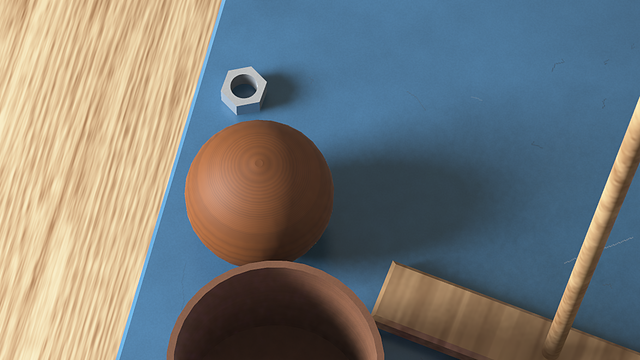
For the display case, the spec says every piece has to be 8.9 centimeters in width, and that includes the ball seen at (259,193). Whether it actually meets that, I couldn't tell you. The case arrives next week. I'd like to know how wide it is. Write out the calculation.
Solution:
Depth ≈ 84.0 cm
Opposite edges: (185, 198), (333, 185)
Size in the image = √((333 - 185)² + (198 - 185)²) = 149 px
Focal length ≈ 1910 px
Actual size = depth · size in the image / focal length = 84.0 · 149 / 1910 = 6.6 cm
